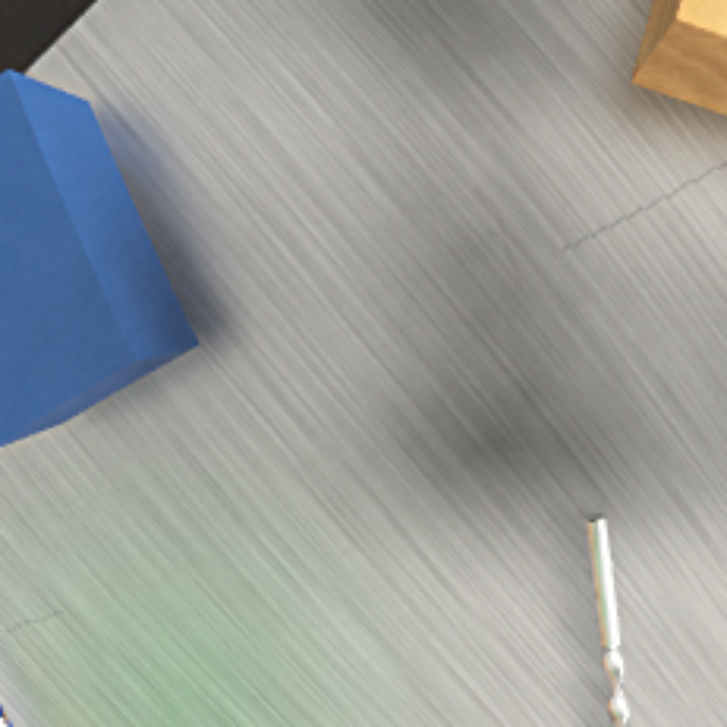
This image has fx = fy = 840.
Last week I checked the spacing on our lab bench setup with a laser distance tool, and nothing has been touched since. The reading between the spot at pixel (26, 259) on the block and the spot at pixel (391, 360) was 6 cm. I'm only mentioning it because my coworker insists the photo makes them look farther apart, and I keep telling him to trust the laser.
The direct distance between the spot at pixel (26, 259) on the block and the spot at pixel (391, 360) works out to 6 cm.
